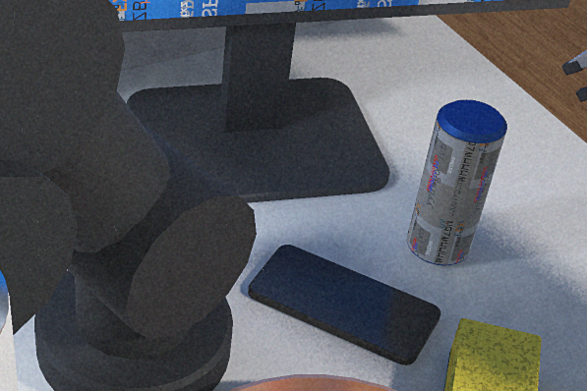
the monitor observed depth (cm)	94.7
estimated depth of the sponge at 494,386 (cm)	75.3
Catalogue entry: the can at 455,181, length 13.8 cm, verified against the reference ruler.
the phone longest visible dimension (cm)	14.1
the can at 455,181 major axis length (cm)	13.8
